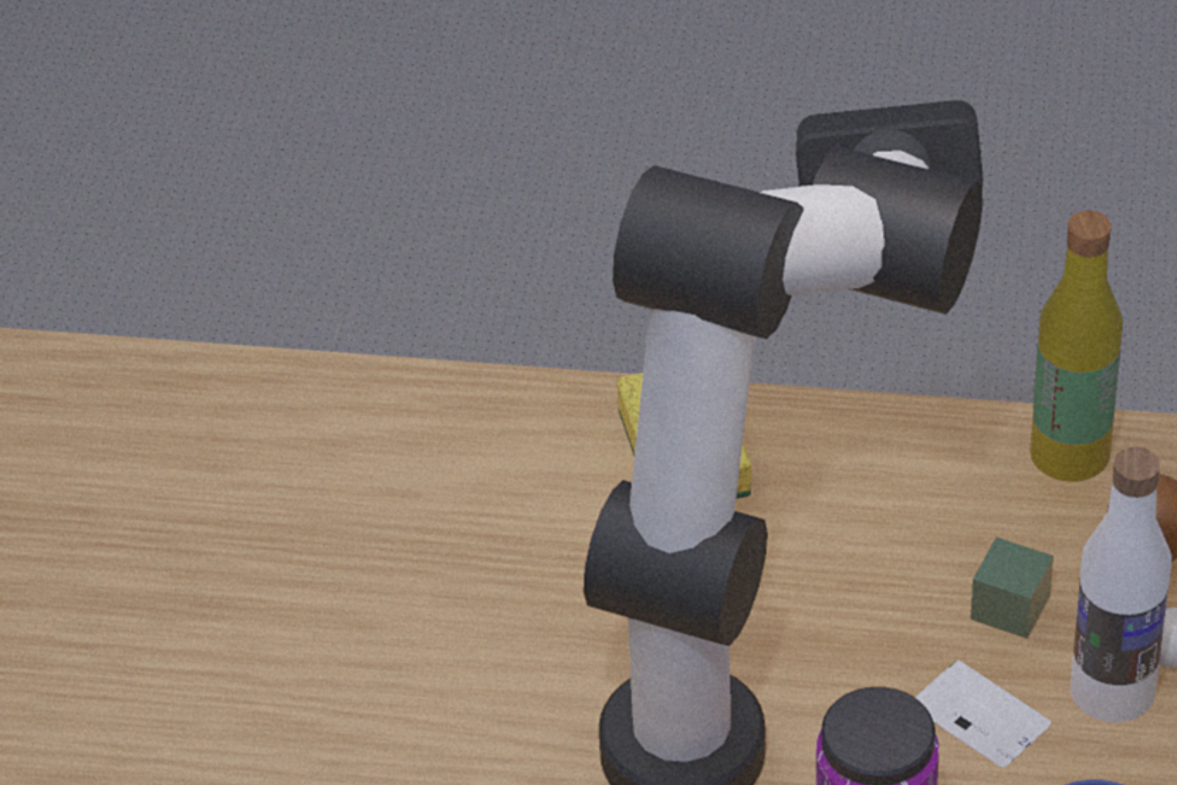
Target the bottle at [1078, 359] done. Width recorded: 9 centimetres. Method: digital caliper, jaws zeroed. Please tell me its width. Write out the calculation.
Actual span = 9.0 cm (as stated)
There's nothing to calculate: the width is 9.0 cm.
